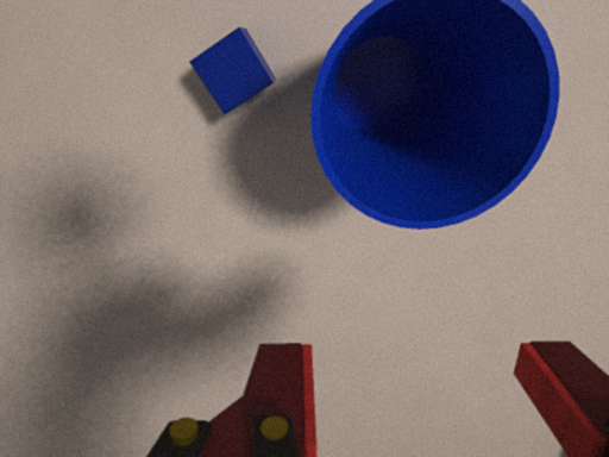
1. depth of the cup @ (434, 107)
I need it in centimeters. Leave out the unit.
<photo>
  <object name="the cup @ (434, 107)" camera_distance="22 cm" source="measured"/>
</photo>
22
